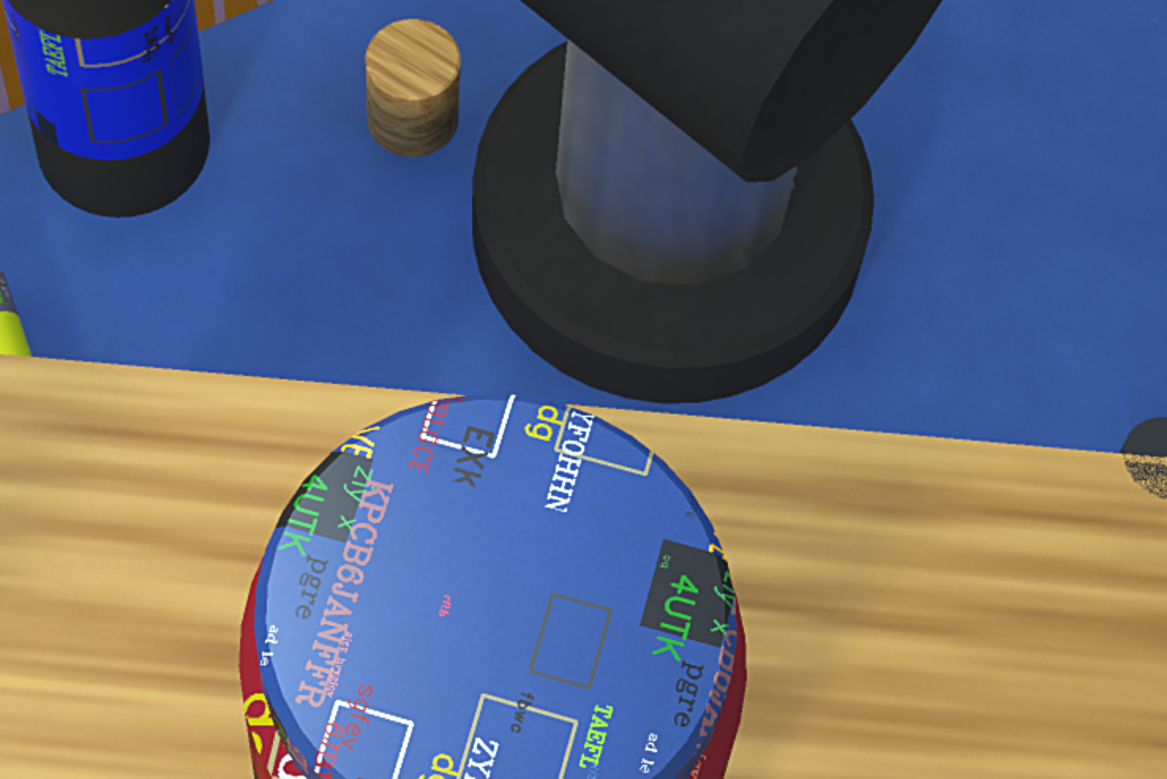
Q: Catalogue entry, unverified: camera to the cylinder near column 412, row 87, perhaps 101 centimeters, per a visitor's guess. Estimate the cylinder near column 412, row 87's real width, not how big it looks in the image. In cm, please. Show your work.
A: Depth ≈ 99.0 cm
Opposite edges: (367, 87), (458, 87)
Apparent size = 458 − 367 = 91 px
Focal length ≈ 2980 px
True size = depth × apparent size ÷ focal length = 99.0 × 91 ÷ 2980 = 3.0 cm
